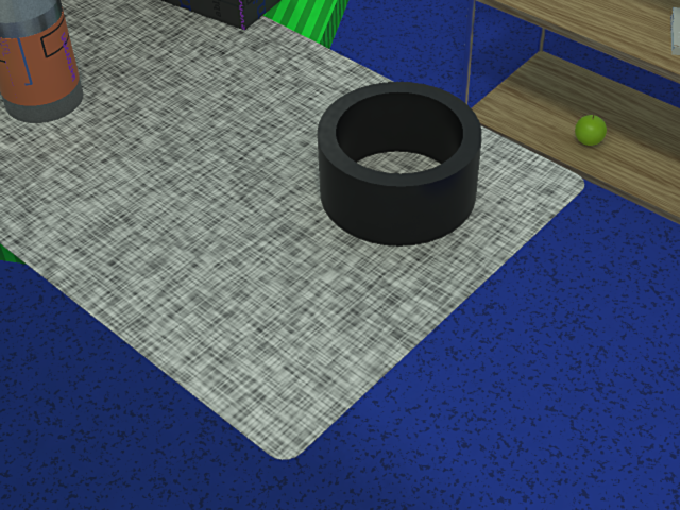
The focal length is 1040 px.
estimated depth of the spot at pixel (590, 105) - 219 cm.
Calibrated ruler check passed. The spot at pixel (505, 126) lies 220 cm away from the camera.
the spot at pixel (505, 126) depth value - 220 cm.
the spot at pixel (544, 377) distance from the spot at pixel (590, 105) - 74 cm.
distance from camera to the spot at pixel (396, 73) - 237 cm.
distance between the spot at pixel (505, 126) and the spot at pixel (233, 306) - 168 cm.
